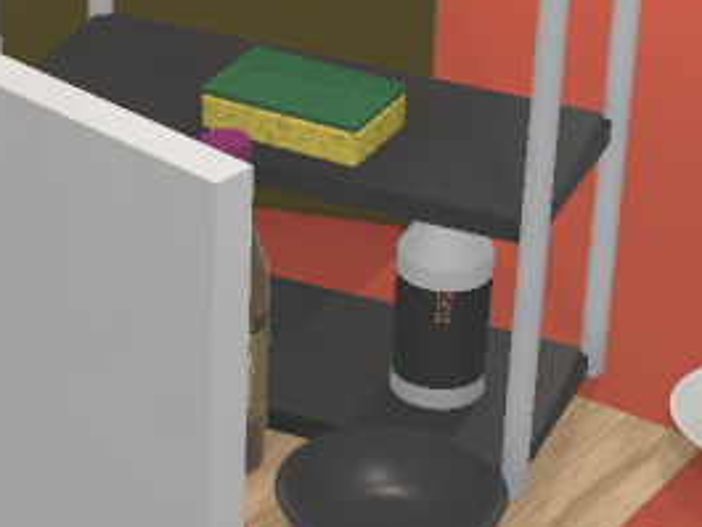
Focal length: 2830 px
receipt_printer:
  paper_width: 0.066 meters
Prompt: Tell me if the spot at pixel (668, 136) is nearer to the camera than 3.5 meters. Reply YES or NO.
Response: YES

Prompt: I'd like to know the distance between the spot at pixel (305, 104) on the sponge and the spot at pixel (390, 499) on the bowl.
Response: 0.26 meters

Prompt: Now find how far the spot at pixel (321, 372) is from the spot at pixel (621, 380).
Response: 0.21 meters

